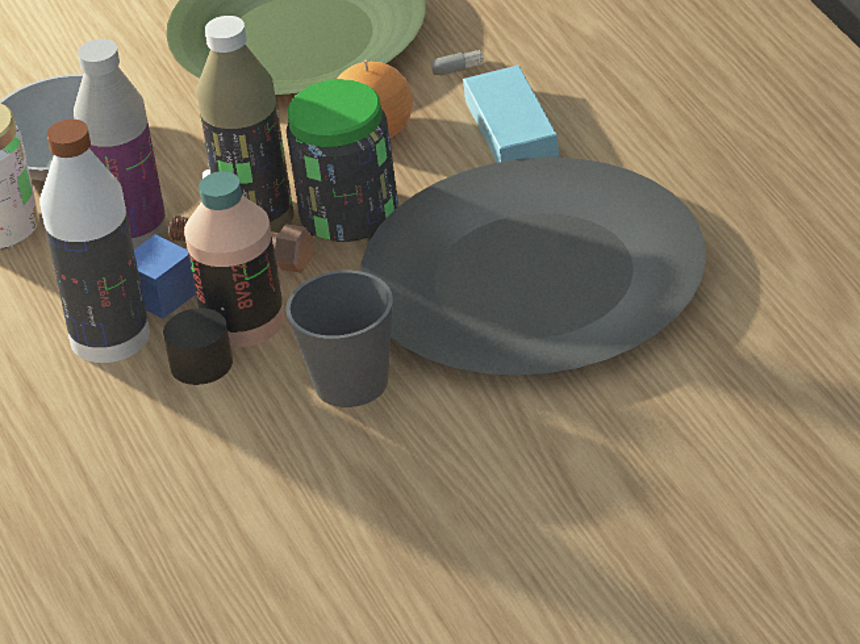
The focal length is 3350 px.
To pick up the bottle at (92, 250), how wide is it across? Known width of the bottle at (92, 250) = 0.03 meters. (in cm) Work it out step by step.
True span = 3.0 cm (as stated)
No estimate is needed, so the answer is 3.0 cm.
